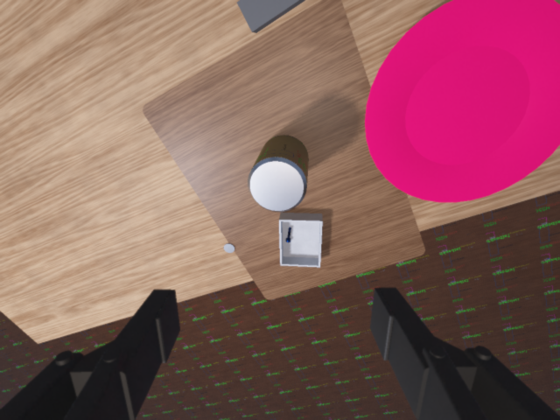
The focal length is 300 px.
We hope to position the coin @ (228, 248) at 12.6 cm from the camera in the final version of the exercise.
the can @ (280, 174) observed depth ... 36.1 cm
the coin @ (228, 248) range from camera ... 55.7 cm
